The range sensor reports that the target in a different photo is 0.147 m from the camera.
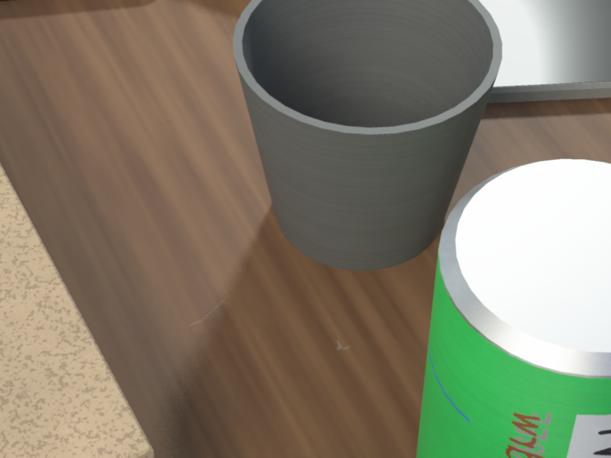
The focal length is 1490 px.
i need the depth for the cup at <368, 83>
0.54 m.

